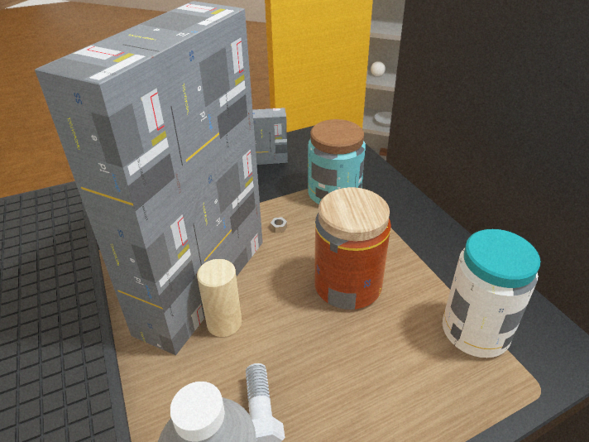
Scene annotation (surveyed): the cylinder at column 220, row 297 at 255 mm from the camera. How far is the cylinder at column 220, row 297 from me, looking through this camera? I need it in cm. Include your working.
Depth = 25.5 cm (given)
So the depth is 25.5 cm.
